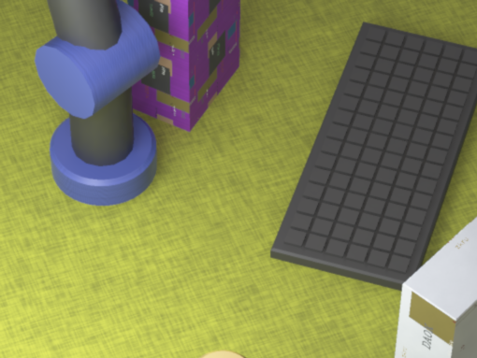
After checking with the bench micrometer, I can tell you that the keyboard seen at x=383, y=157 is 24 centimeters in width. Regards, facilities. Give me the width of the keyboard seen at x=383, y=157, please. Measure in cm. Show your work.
True span = 24.0 cm (given)
So the width is 24.0 cm.
